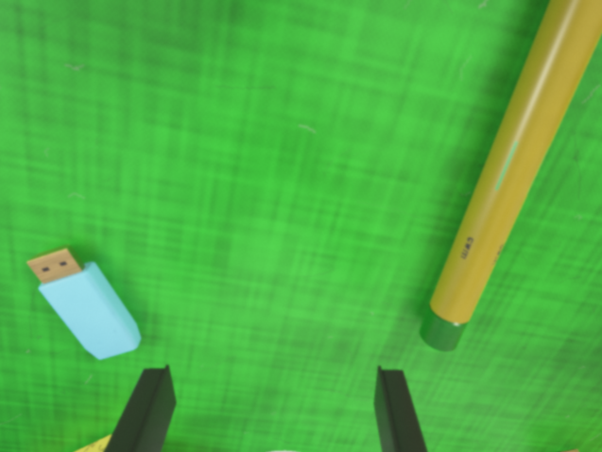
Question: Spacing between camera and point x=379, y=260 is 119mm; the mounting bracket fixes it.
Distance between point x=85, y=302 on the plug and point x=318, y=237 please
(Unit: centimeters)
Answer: 6.5 cm

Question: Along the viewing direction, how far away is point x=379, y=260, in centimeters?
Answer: 11.9 cm

